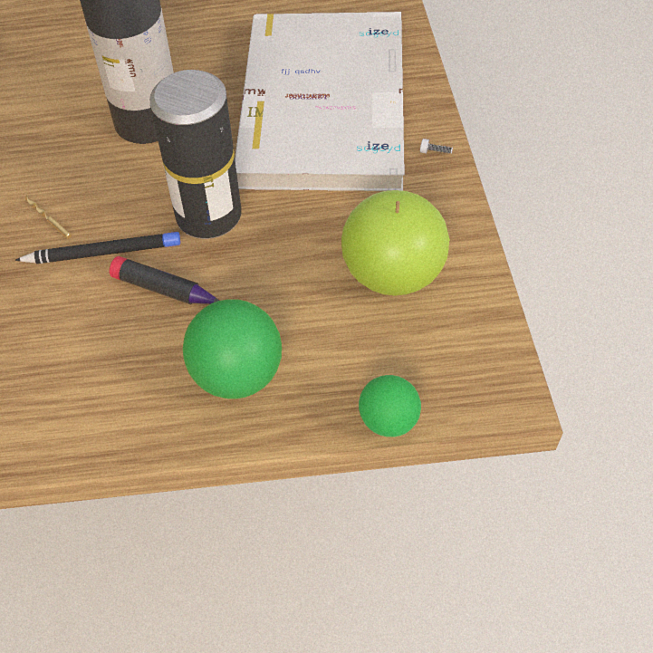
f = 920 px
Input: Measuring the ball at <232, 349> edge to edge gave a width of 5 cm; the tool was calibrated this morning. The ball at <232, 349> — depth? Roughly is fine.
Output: That's 46 cm.
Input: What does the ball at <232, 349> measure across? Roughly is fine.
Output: 5 cm
